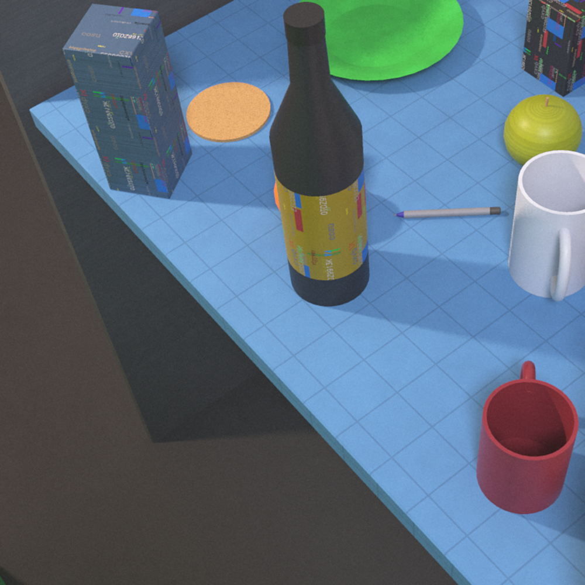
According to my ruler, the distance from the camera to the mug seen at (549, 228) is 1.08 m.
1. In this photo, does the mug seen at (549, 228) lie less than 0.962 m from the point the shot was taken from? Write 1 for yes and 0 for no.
0
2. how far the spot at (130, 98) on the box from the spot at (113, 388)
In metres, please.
I get 1.291 m.
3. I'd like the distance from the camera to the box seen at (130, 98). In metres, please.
That's 1.195 m.
